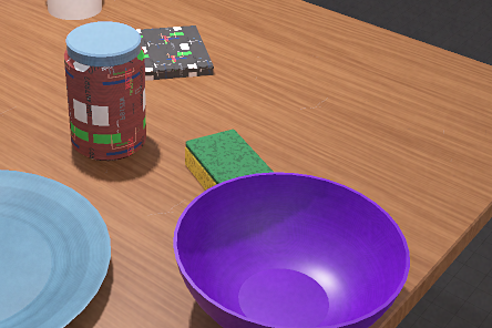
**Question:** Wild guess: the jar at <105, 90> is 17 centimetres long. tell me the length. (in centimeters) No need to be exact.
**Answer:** I make the jar at <105, 90> about 15 centimetres.

